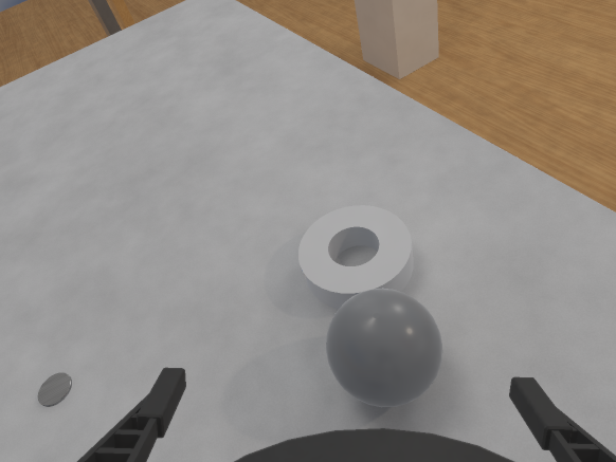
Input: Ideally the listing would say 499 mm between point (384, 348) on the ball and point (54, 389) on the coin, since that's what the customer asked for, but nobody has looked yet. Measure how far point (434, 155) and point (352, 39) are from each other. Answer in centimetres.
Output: 193.3 centimeters
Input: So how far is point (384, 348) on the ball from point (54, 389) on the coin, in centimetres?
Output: 21.5 centimeters
